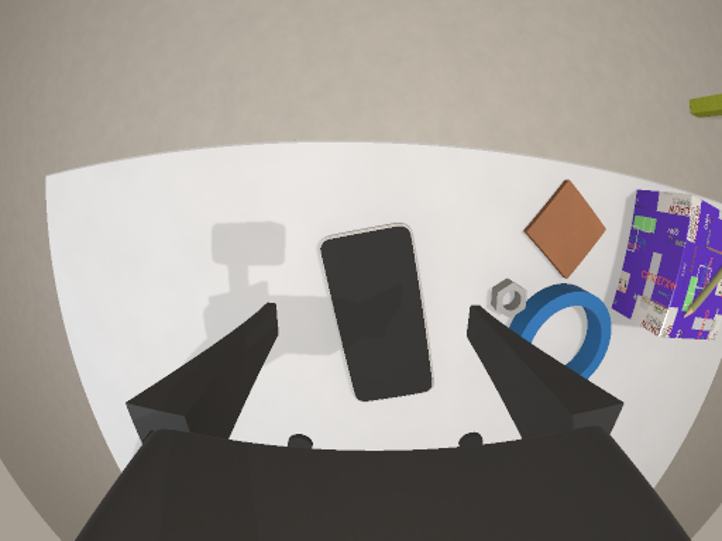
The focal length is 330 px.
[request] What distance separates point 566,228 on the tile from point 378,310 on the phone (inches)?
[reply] ~6.5 inches.
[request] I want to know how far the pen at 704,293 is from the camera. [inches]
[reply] ~6.5 inches.
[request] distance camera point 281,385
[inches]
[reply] ~11 inches.
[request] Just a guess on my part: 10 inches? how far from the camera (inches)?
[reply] ~11 inches.
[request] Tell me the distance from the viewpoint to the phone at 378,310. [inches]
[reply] ~9.8 inches.
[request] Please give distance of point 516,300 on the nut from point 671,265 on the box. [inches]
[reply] ~5.4 inches.
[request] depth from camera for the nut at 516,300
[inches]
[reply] ~9.6 inches.
